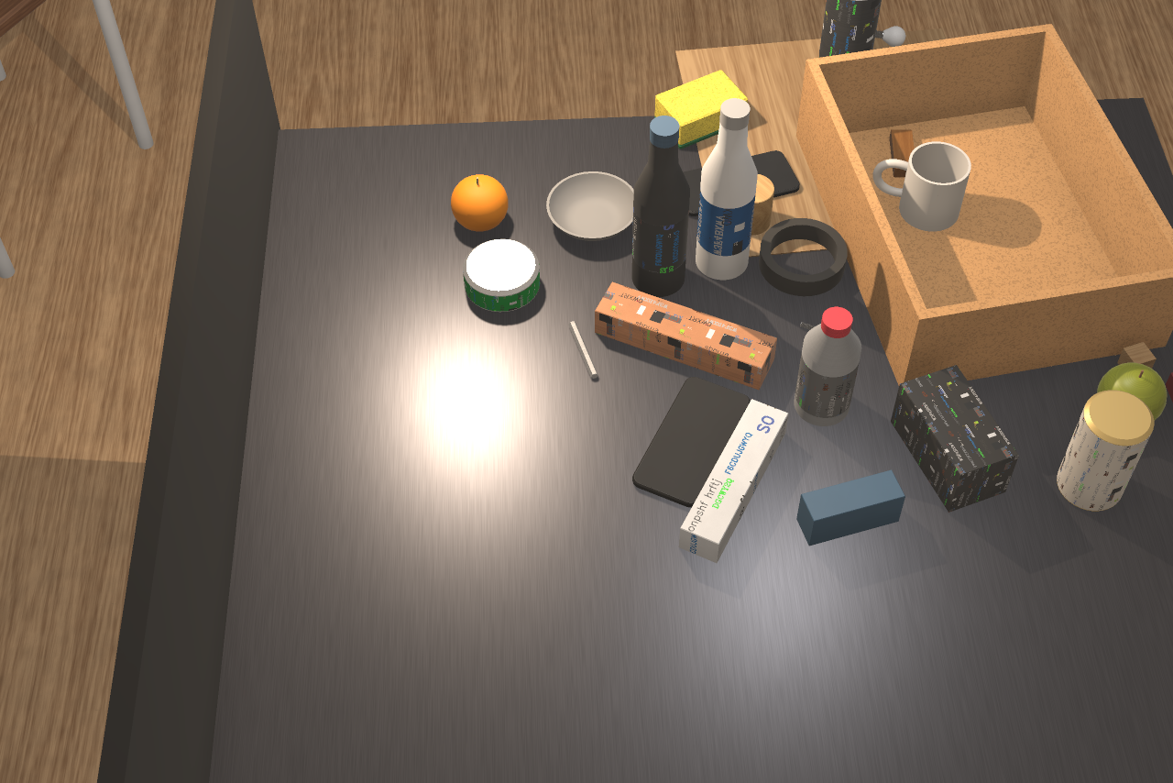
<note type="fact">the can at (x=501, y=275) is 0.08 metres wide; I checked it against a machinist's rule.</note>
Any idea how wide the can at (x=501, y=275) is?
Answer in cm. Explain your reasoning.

Real size = 8.0 cm (from the question)
There's nothing to calculate: the width is 8.0 cm.
